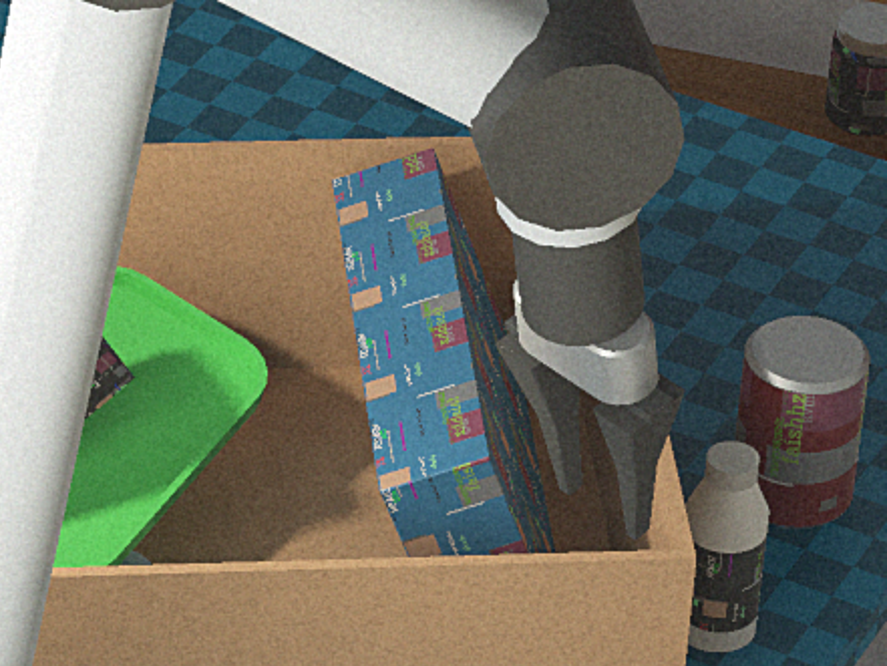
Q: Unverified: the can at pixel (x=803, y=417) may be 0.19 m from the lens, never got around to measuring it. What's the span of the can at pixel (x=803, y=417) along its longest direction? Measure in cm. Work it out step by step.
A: Depth ≈ 308.3 cm
Opposite edges: (786, 525), (812, 316)
Size in pixels = √((812 − 786)² + (525 − 316)²) = 211 px
Focal length ≈ 5180 px
Real size = depth × size in pixels ÷ focal length = 308.3 × 211 ÷ 5180 = 12.6 cm
